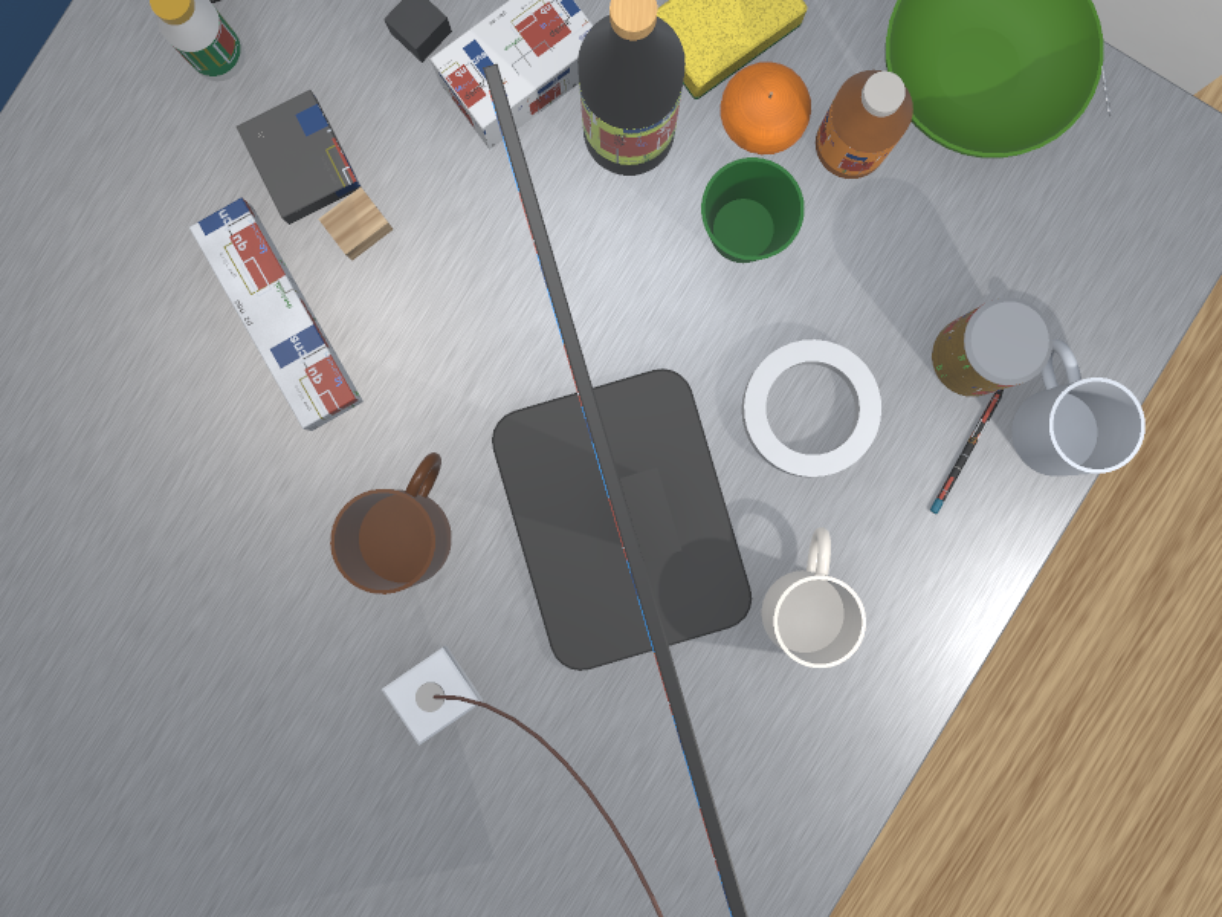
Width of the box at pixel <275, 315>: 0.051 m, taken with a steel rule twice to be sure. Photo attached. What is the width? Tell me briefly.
The box at pixel <275, 315> has a width of 0.051 m.

